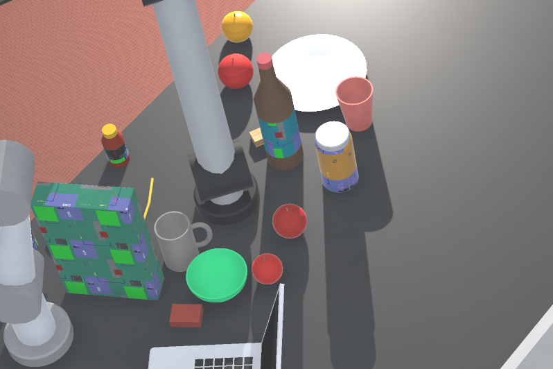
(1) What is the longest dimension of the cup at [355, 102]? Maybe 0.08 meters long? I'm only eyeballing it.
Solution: Approx. 0.11 meters.
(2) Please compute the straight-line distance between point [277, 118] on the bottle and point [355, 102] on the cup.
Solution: Approx. 0.24 meters.
